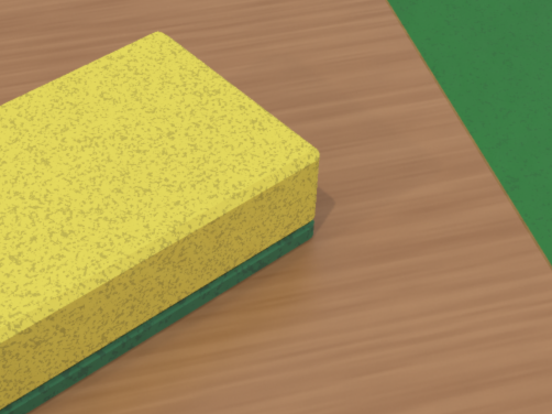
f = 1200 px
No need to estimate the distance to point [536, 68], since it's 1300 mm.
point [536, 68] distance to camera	1300 mm
